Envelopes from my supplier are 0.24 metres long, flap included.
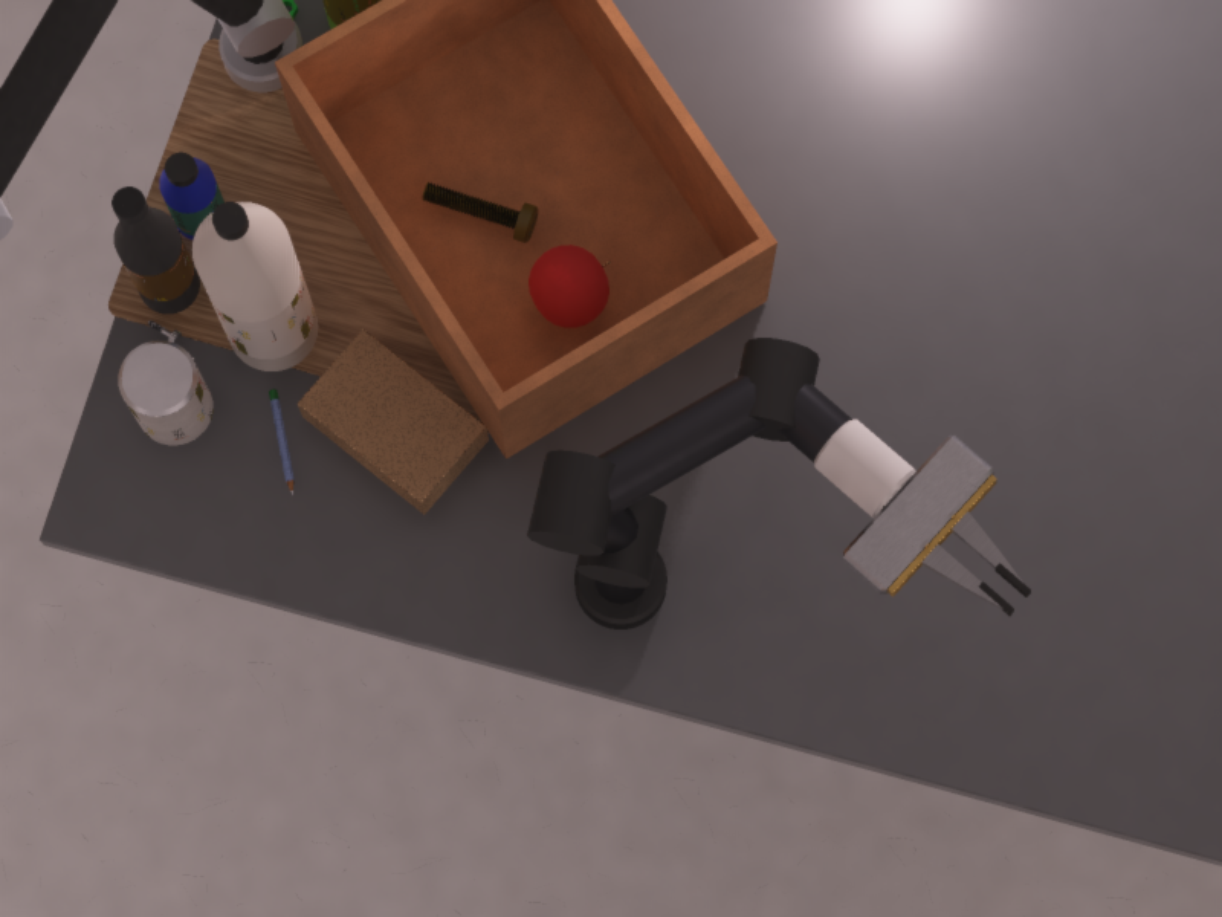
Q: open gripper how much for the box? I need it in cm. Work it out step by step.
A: Distance ≈ 253.3 cm
Endpoints: (360, 461), (426, 379)
Apparent size = √((426 - 360)² + (461 - 379)²) = 105 px
Focal length ≈ 2670 px
Real size = distance · apparent size / focal length = 253.3 · 105 / 2670 = 10.0 cm
